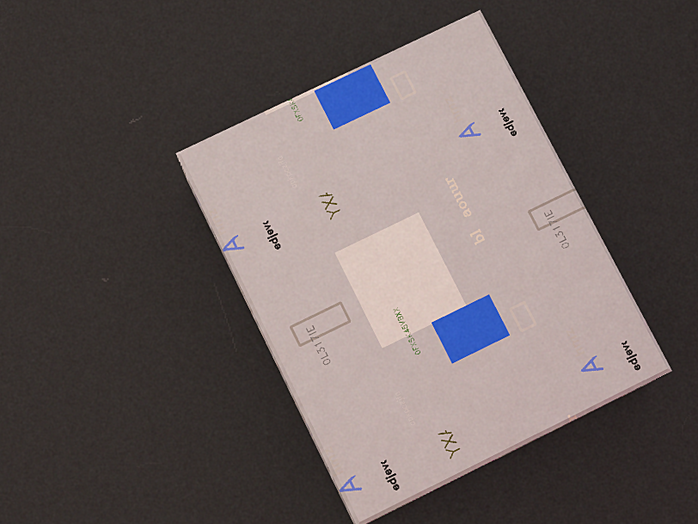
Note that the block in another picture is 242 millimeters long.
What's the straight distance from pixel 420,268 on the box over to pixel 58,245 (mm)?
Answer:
85
